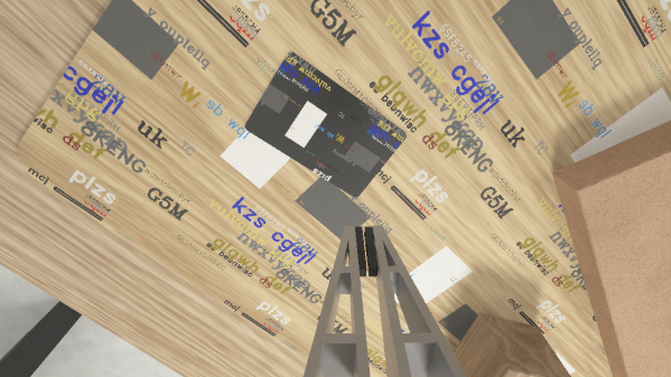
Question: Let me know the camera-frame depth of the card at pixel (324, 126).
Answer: 21.6 cm

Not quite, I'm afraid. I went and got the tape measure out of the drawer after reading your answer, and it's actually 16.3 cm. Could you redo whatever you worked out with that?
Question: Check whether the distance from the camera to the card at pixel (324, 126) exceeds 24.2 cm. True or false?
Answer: False

